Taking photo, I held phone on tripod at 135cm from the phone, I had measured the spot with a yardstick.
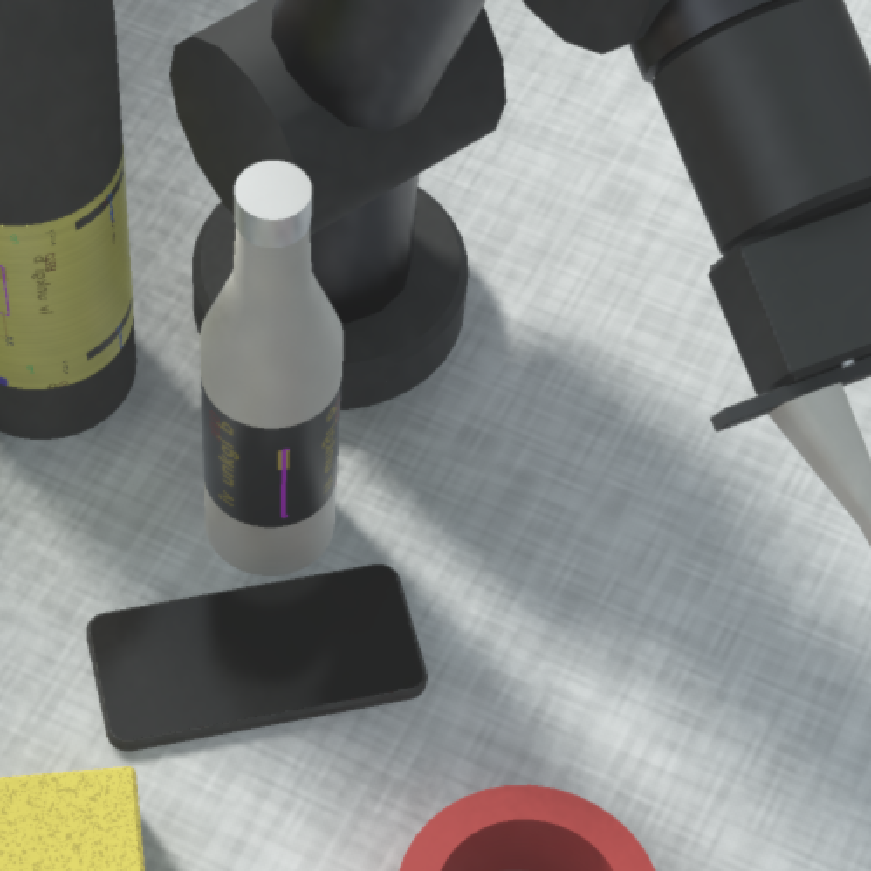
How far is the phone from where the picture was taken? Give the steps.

Depth ~ 135.0 cm (your figure)
So the depth is 135.0 cm.
